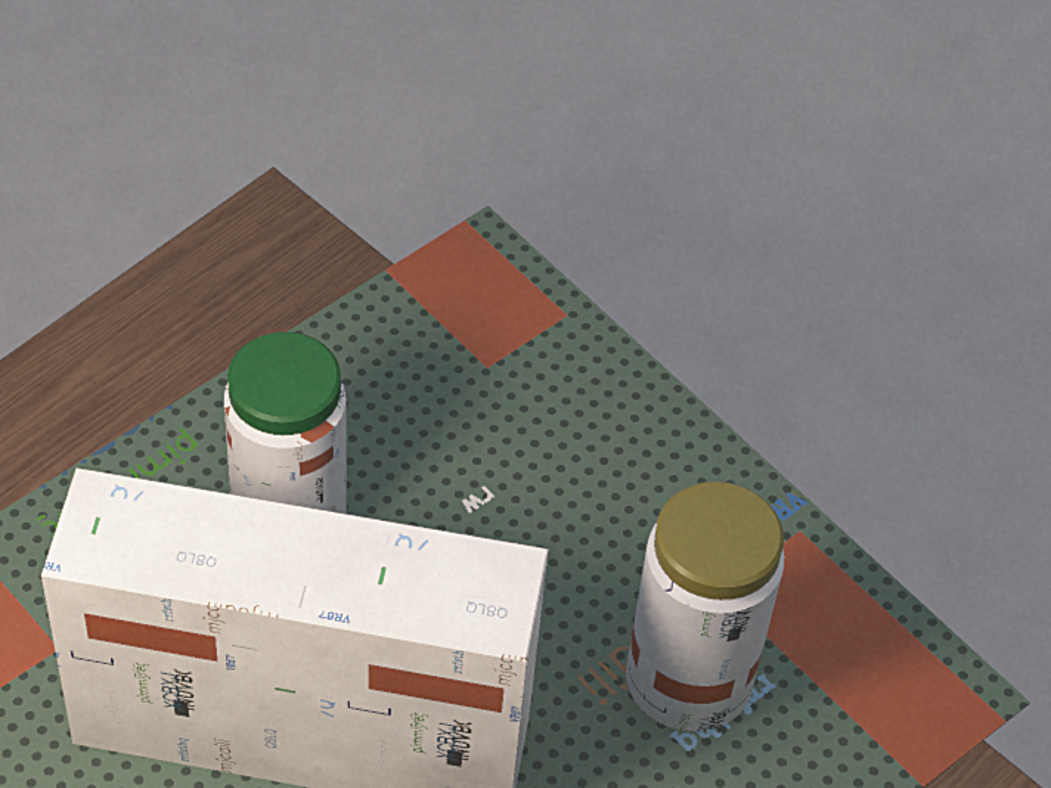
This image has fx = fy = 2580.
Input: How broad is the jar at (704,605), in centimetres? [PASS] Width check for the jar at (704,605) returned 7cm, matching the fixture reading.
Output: 7cm
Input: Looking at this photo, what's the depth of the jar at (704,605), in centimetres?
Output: That's 133cm.
